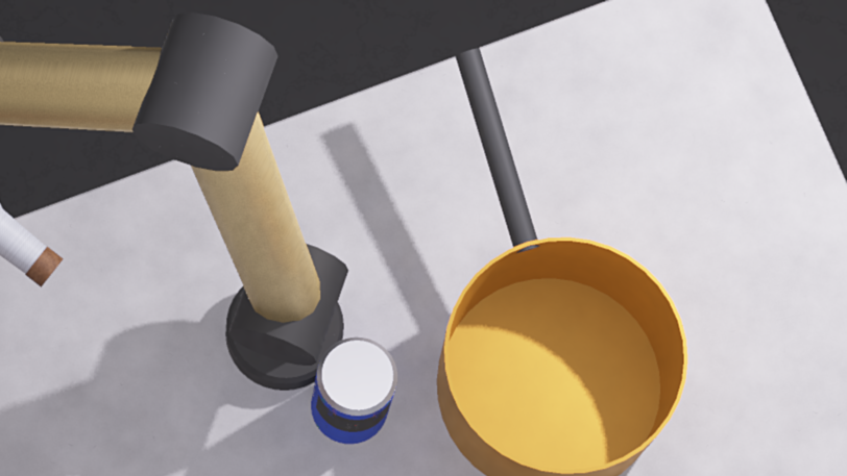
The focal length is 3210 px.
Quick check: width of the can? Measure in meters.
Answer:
0.06 m
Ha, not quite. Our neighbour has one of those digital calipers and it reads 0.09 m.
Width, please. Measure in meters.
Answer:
0.09 m
